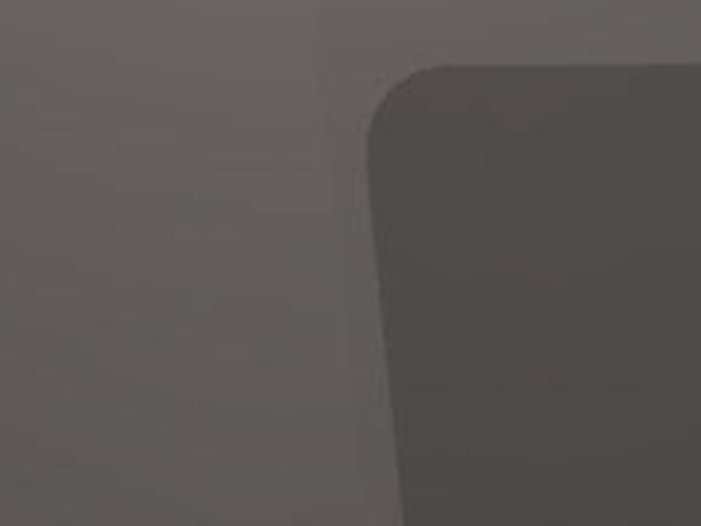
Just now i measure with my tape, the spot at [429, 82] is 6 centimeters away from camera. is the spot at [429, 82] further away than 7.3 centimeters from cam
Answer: Nope
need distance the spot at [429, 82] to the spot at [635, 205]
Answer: About 1.2 centimeters
